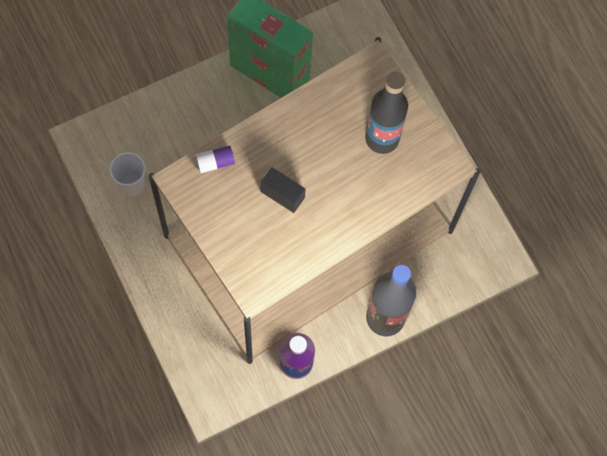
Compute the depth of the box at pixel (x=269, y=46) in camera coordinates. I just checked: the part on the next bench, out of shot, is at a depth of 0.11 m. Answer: 2.33 m.
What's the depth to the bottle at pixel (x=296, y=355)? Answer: 2.21 m.
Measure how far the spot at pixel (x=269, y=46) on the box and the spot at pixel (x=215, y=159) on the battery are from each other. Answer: 0.35 m.
